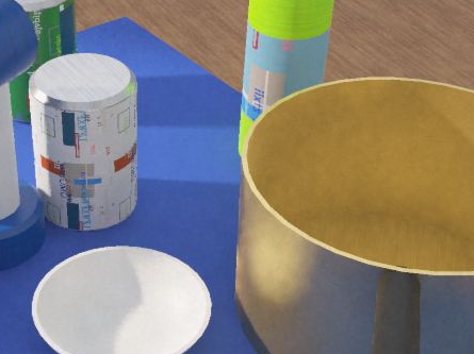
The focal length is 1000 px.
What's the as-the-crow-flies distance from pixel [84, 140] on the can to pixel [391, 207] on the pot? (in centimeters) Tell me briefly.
~23.1cm
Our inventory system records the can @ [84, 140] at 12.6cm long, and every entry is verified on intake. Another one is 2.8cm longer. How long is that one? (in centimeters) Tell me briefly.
That would be 15.4cm.
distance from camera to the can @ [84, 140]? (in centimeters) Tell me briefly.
It's 67cm away.
